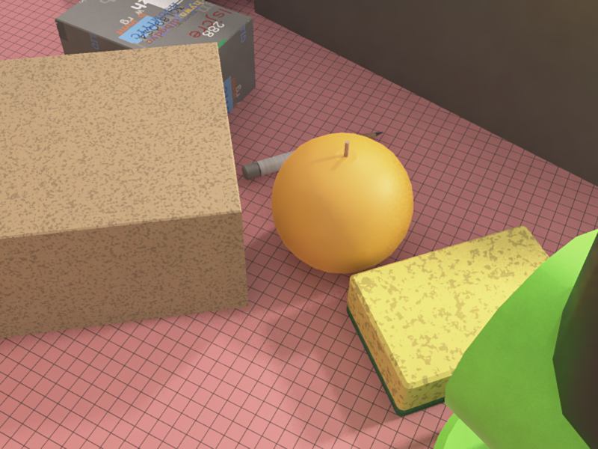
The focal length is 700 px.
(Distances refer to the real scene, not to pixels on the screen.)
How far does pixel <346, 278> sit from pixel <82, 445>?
172 mm
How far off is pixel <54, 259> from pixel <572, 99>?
325 mm
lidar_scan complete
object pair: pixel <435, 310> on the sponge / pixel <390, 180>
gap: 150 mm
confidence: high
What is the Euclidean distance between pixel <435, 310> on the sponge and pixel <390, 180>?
150 mm
